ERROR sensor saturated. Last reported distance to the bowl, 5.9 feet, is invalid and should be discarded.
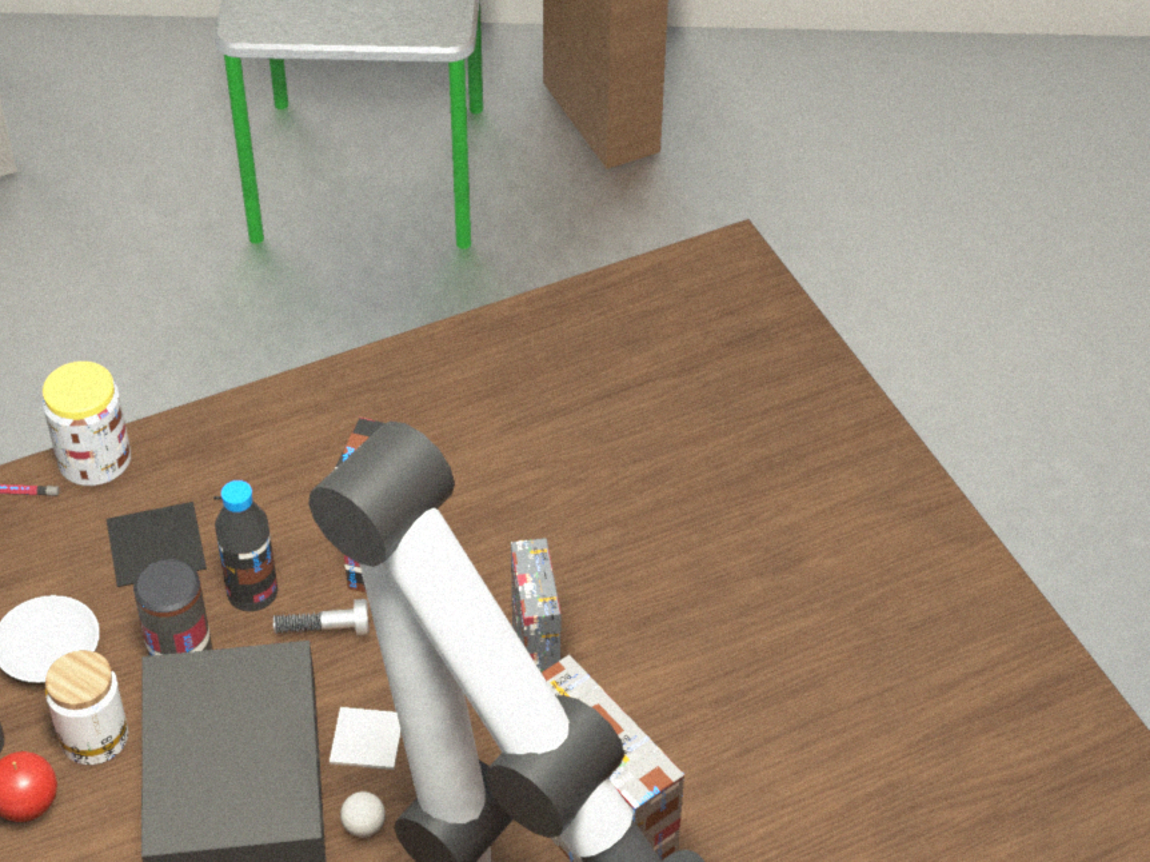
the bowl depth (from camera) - 7.4 feet.
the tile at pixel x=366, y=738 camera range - 7.1 feet.
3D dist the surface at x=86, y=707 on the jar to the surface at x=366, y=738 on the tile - 0.9 feet.
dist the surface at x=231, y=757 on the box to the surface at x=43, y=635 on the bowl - 1 foot.
